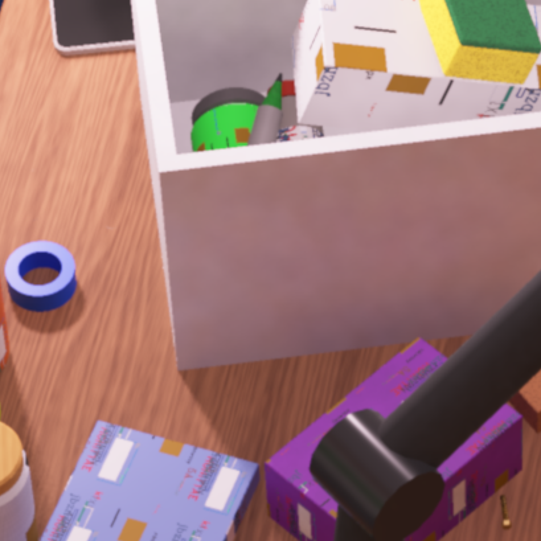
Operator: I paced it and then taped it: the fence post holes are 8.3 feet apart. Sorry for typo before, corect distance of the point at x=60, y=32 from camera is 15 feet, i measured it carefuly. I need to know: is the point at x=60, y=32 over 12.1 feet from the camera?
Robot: Yes
